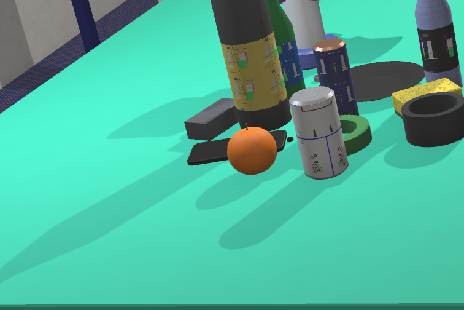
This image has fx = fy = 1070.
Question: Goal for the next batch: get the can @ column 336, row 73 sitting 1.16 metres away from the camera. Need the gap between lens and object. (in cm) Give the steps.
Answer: Real size ~ 12.4 cm
Endpoints: (327, 39), (342, 115)
Size in the image = sqrt((342 - 327)**2 + (115 - 39)**2) = 77 px
Depth = focal length * real size / size in the image = 1070 * 12.4 / 77 = 172.3 cm
